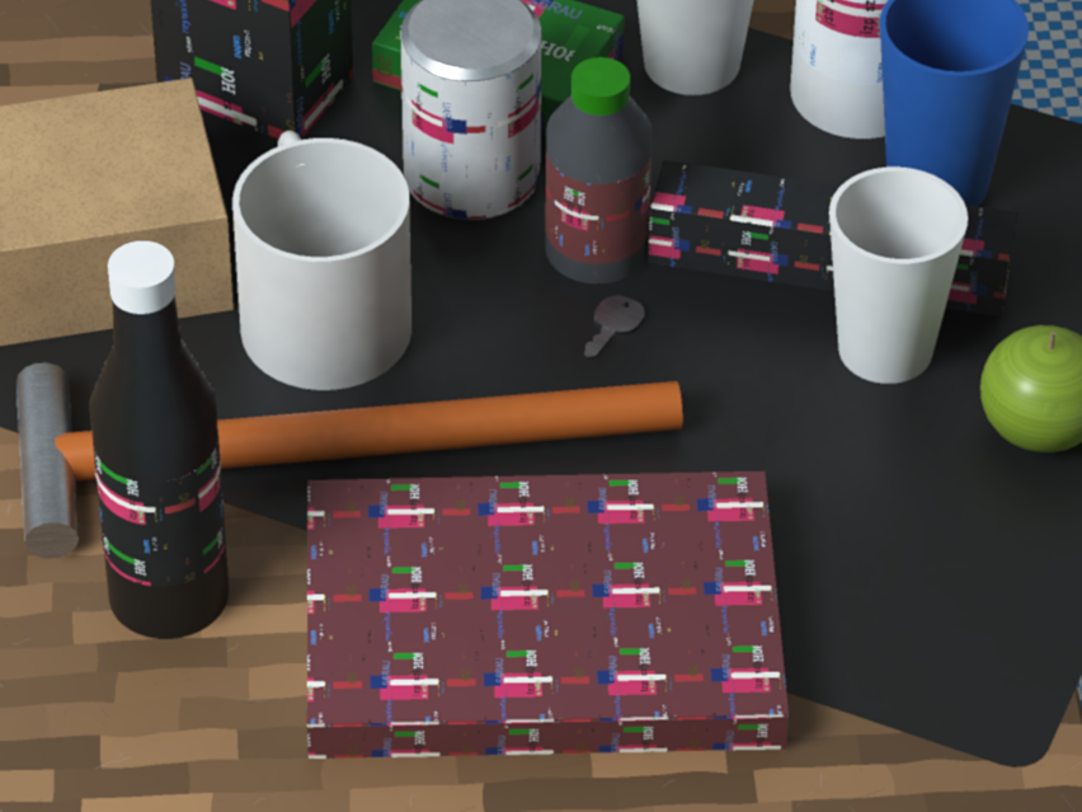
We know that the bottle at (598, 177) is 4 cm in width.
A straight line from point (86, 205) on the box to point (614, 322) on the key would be 21 cm long.
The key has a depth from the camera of 164 cm.
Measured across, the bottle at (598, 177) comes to 4 cm.
